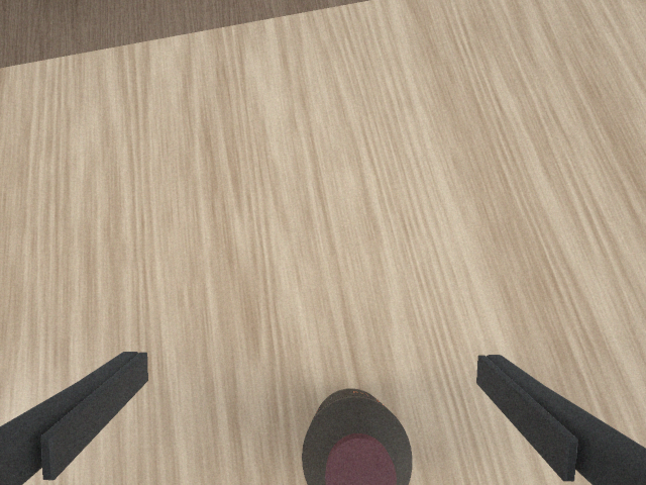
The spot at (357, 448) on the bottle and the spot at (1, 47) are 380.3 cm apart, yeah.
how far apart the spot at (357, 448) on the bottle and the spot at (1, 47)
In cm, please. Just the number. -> 380.3
